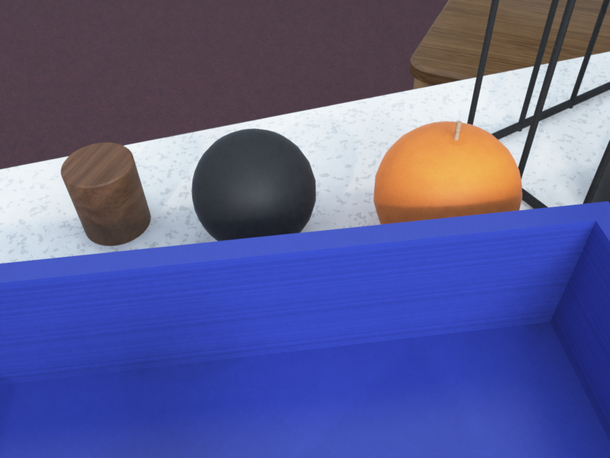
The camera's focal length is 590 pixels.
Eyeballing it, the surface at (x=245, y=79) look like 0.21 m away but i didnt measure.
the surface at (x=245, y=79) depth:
1.833 m.
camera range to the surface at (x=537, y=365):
0.28 m.
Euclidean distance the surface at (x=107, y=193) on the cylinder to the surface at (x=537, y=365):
0.238 m.
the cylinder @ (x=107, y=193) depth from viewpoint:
0.32 m.
